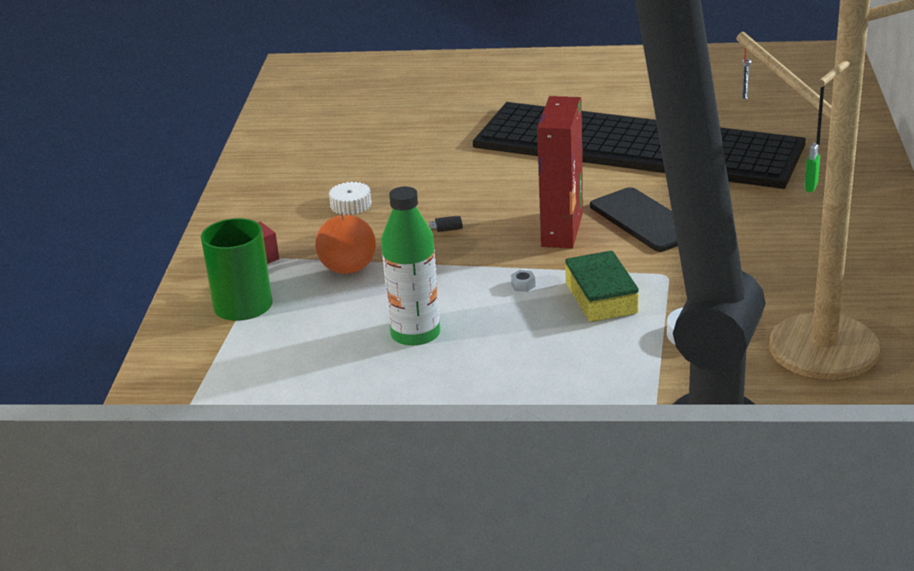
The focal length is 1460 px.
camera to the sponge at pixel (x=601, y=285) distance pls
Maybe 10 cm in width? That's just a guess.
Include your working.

Physical size ≈ 7.3 cm
Edge pixels: (571, 291), (633, 280)
Size in the image = sqrt((633 - 571)^2 + (291 - 280)^2) = 63 px
Depth = focal length * physical size / size in the image = 1460 * 7.3 / 63 = 169.2 cm
